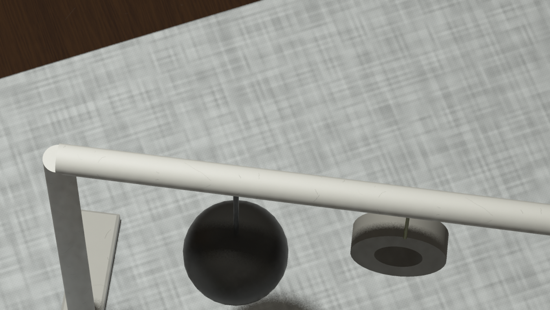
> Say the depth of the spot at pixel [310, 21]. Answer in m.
roughly 1.85 meters
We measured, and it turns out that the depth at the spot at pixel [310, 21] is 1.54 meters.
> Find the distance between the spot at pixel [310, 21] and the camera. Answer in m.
1.54 meters
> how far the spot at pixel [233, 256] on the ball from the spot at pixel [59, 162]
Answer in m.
roughly 0.12 meters
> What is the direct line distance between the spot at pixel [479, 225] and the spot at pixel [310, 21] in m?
roughly 0.33 meters
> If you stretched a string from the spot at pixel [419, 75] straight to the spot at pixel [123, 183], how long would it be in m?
roughly 0.2 meters
